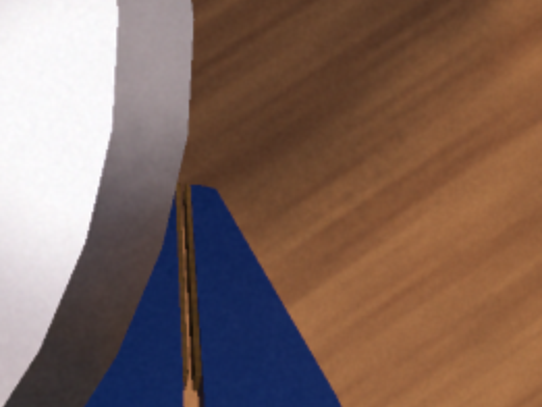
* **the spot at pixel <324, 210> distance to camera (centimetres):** 16.3
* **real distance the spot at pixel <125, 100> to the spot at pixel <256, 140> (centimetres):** 12.7
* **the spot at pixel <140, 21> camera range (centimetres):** 2.9
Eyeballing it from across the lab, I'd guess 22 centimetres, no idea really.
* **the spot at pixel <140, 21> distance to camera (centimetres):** 2.9
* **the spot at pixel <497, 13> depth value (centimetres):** 16.7
